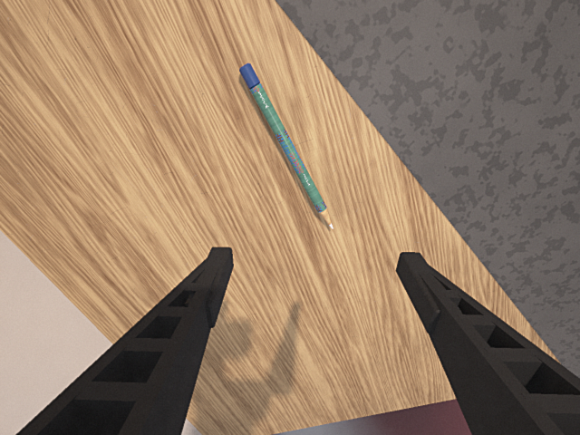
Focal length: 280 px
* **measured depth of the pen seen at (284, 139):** 21 centimetres
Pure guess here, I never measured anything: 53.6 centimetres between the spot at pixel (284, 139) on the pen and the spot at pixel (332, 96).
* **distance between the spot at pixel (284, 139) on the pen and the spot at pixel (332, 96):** 4.7 centimetres
